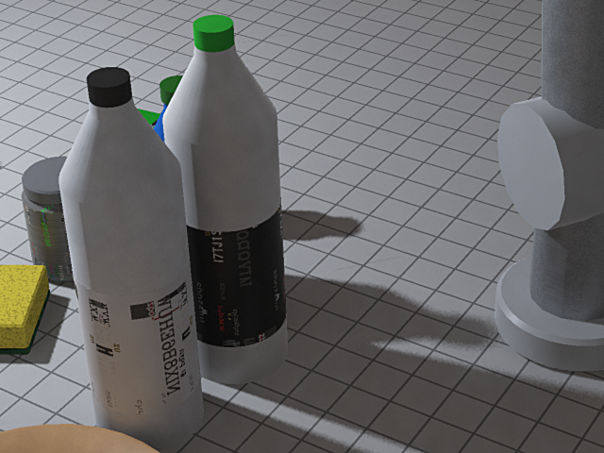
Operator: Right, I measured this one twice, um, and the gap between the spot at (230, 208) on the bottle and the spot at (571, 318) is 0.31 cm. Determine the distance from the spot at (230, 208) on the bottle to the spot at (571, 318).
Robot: About 0.31 m, going by the photo. Is 0.31 cm a typo?
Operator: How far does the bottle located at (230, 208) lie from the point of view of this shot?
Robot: 1.05 m, roughly.
